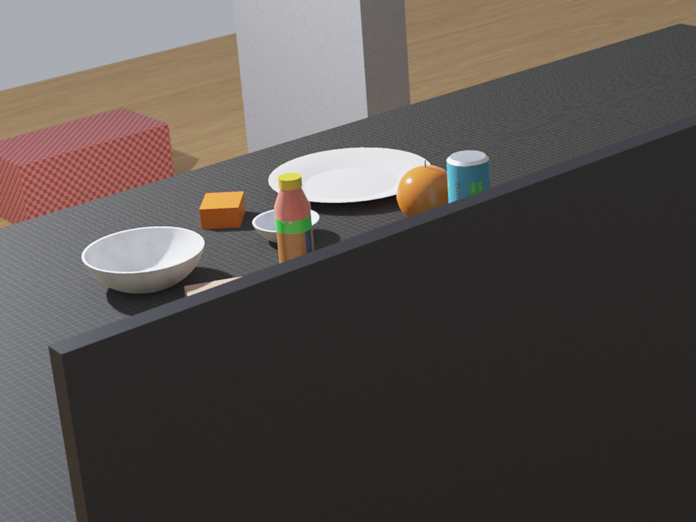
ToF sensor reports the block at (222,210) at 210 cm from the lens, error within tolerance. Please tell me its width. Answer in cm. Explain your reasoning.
Depth = 210.0 cm (given)
Opposite edges: (199, 211), (244, 209)
Size in the image = sqrt((244 - 199)^2 + (211 - 209)^2) = 45 px
Focal length: about 1490 px
True size = depth * size in the image / focal length = 210.0 * 45 / 1490 = 6.3 cm
